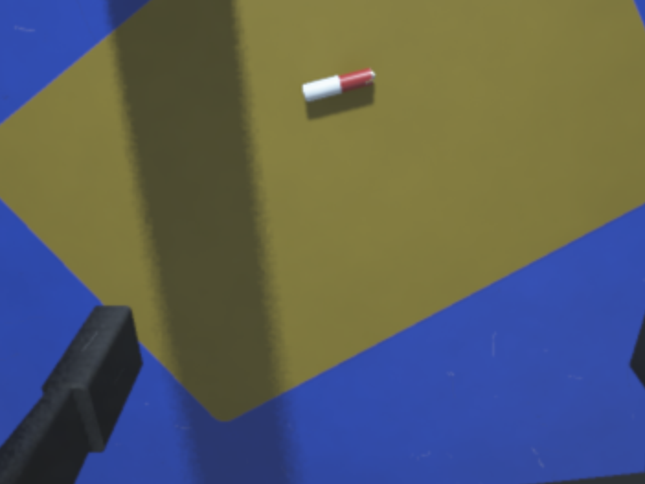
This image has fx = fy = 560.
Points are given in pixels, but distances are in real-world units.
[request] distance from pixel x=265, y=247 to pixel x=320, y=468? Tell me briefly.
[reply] About 0.23 metres.
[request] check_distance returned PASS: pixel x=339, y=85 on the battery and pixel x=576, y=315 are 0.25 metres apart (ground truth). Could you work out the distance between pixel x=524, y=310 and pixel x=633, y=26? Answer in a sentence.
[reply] It comes to 0.2 metres.
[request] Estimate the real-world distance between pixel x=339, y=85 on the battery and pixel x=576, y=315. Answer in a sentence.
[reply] It comes to 0.25 metres.
